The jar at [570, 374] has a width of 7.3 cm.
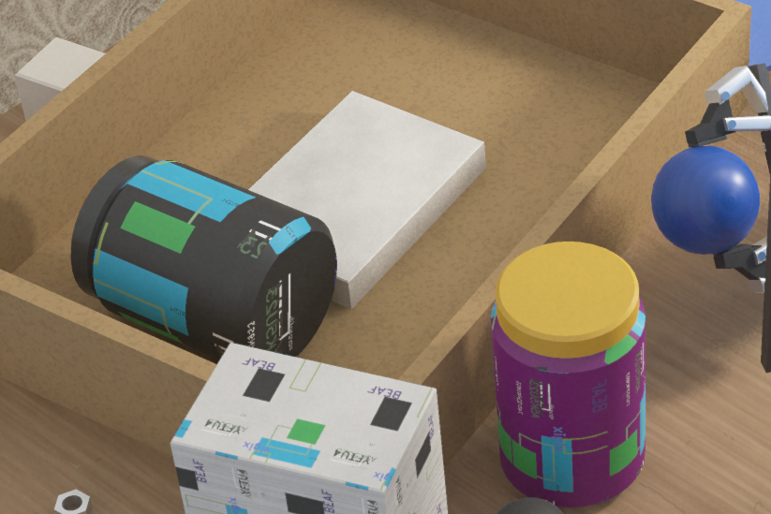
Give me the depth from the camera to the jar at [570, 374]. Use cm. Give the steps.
Actual size = 7.3 cm (given)
Edge pixels: (495, 374), (644, 374)
Size in the image = 644 - 495 = 149 px
Focal length: about 2290 px
Depth = focal length * actual size / size in the image = 2290 * 7.3 / 149 = 112.2 cm
